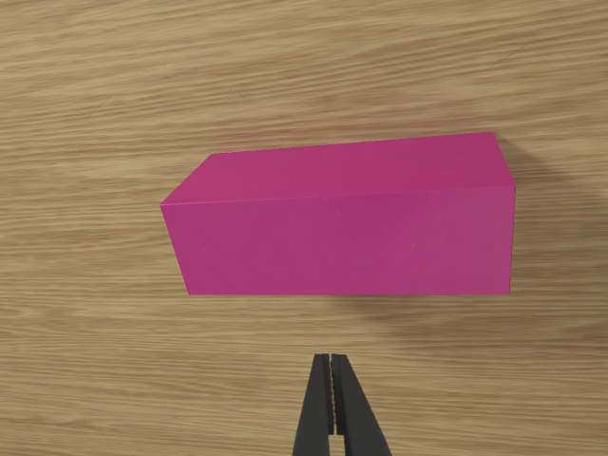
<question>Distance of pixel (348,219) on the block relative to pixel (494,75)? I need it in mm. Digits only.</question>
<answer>90</answer>
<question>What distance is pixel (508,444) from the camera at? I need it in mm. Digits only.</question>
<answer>304</answer>
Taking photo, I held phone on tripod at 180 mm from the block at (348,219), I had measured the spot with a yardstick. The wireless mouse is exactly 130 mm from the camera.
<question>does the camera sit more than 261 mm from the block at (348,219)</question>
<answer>no</answer>
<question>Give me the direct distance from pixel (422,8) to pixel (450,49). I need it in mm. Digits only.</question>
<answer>20</answer>
